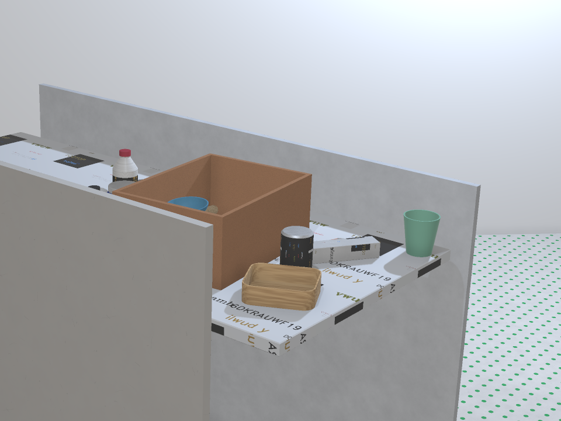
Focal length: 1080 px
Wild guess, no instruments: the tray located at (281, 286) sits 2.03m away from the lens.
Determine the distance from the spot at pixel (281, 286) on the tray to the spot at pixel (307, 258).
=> 0.09m
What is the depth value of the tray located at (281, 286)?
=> 2.4m
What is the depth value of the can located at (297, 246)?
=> 2.41m
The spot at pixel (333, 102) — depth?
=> 4.93m
